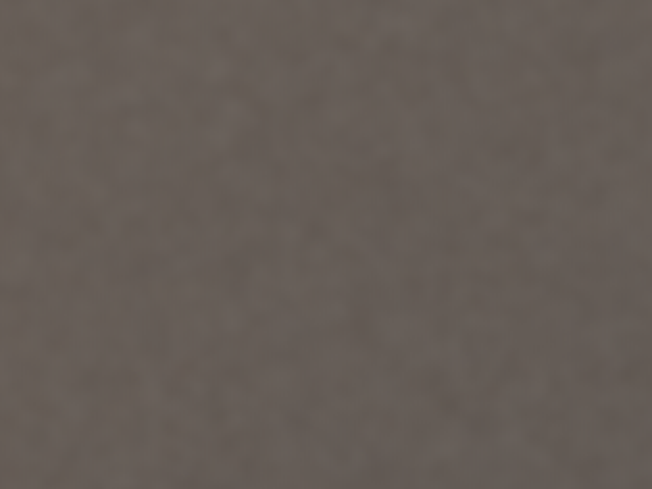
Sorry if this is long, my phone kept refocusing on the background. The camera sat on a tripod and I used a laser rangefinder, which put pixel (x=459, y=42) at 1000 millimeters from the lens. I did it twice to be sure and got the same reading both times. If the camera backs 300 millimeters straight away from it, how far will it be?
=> 1300 millimeters.
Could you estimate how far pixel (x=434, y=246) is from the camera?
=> 1025 millimeters.
